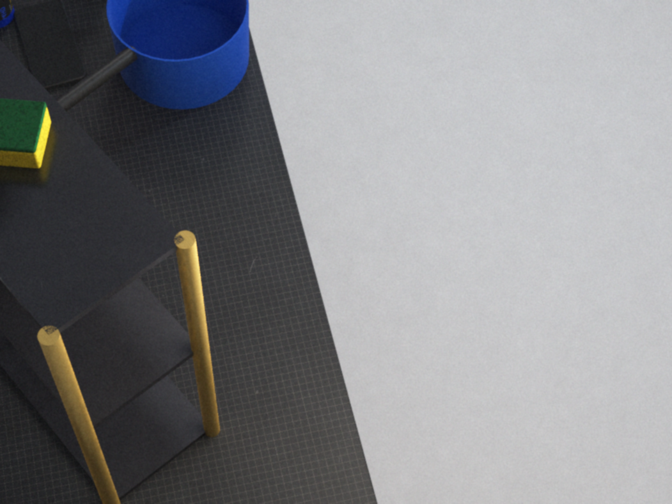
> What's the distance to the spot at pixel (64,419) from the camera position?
1.6 m.
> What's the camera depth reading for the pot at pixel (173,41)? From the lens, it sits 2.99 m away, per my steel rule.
2.99 m.
